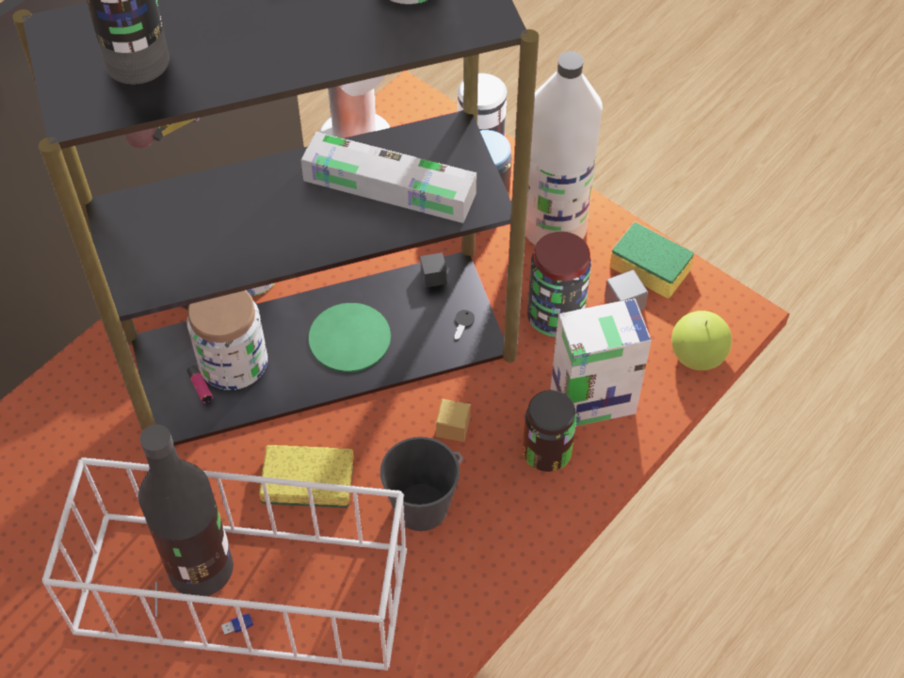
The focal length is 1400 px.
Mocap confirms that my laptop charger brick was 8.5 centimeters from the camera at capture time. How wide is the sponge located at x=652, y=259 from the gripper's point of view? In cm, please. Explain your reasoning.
Distance from the camera: about 183.8 cm
Opposite edges: (640, 279), (663, 236)
Size in the image = sqrt((663 - 640)^2 + (279 - 236)^2) = 49 px
Physical size = distance from the camera * size in the image / focal length = 183.8 * 49 / 1400 = 6.4 cm
